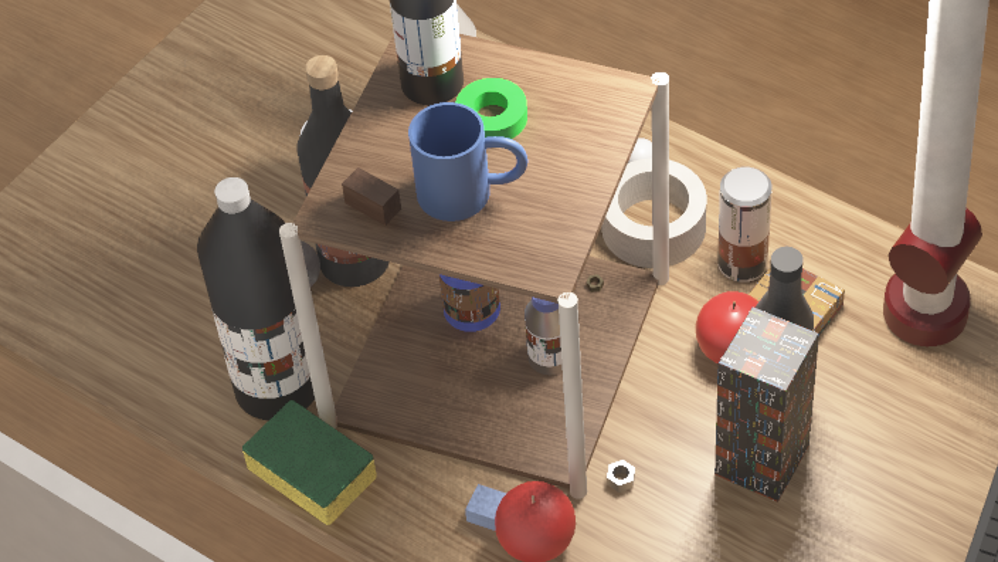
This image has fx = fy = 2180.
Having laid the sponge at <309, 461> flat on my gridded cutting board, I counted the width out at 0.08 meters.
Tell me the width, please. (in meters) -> 0.08 meters
